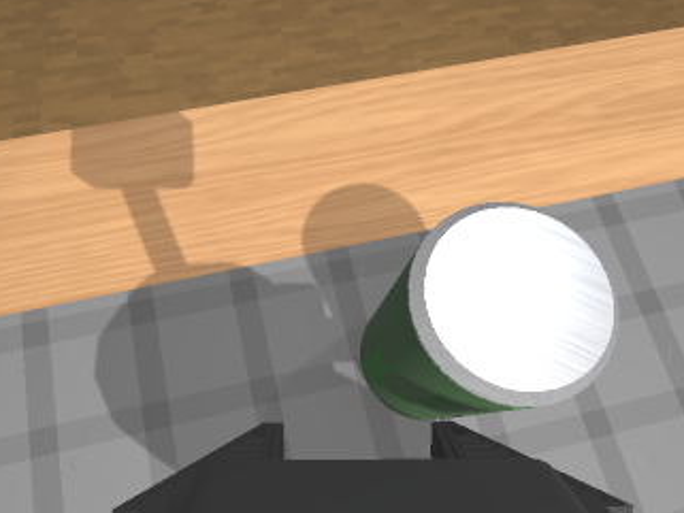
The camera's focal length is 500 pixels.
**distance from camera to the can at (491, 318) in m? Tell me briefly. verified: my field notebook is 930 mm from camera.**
Measured from the camera, the can at (491, 318) is 0.151 metres away.

